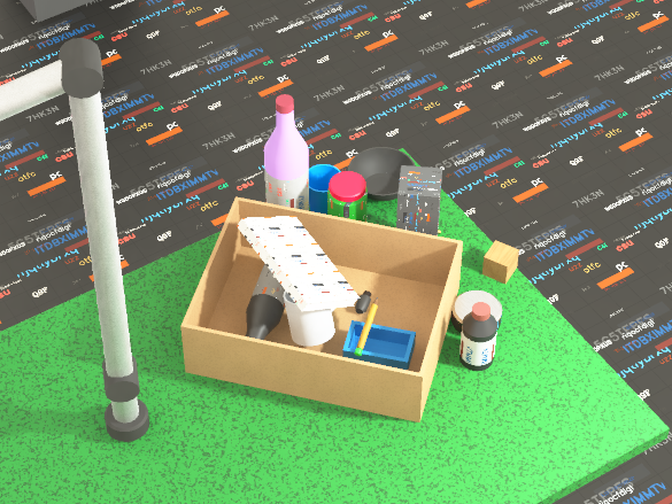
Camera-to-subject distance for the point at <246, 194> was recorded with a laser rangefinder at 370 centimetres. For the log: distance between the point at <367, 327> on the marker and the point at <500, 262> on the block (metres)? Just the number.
0.23
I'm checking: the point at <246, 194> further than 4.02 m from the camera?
nope
